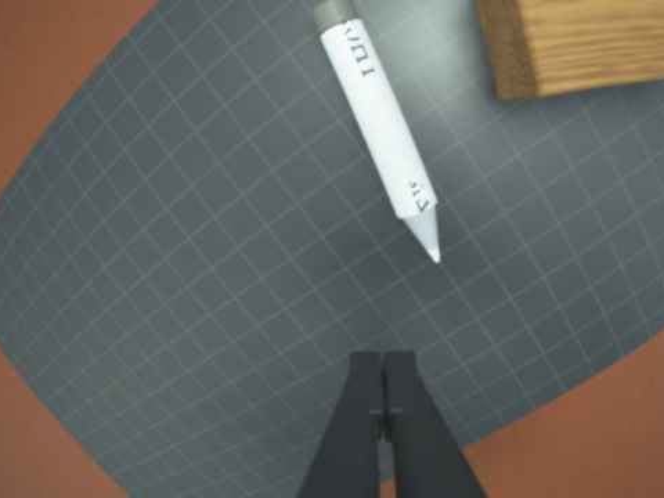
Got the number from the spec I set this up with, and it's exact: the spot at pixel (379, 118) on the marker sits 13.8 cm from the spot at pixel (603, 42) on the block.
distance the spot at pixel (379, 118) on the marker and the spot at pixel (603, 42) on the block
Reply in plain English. You said it's 13.8 cm.
